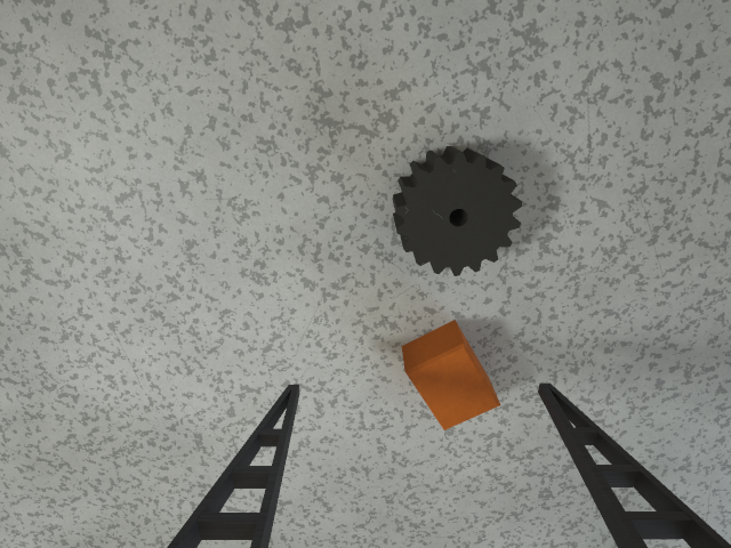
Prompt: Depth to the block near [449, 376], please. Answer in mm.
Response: Approximately 164 millimeters.

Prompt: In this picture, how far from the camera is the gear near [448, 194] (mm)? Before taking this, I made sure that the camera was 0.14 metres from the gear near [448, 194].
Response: Based on your figure, 140 millimeters.

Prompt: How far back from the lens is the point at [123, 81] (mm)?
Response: It's 147 millimeters away.

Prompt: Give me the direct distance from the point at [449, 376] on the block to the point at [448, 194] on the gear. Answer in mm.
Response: 71 millimeters

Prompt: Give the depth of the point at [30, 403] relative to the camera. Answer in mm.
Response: It's 198 millimeters away.

